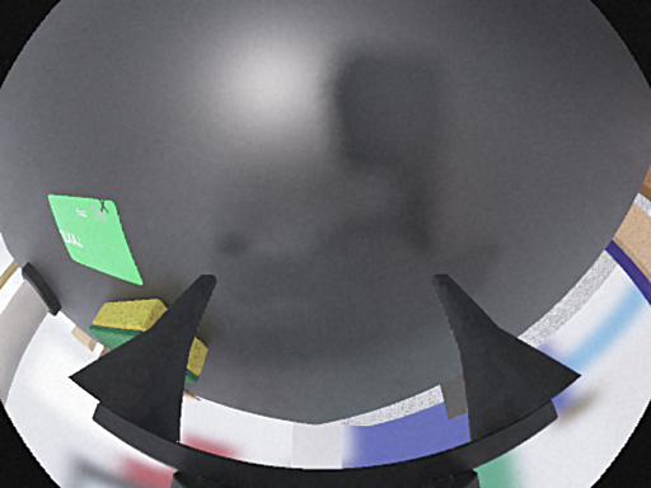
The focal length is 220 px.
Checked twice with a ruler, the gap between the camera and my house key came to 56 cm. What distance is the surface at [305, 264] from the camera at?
8.7 cm.
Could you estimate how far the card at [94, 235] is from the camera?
7.8 cm.
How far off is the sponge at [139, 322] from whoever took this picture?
8.8 cm.
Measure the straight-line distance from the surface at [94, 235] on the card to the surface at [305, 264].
12.3 cm.
